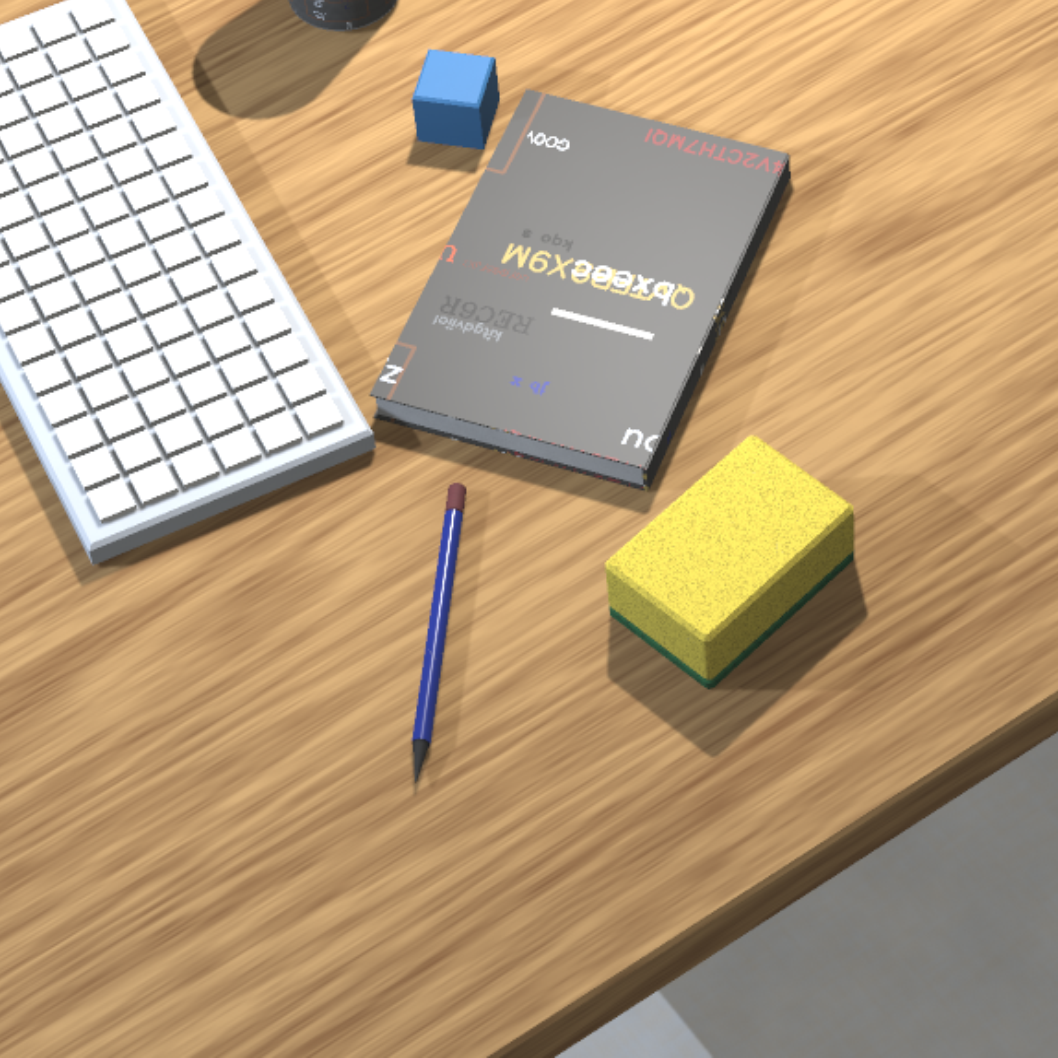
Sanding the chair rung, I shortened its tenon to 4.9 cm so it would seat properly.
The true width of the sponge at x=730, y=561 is 7 cm.
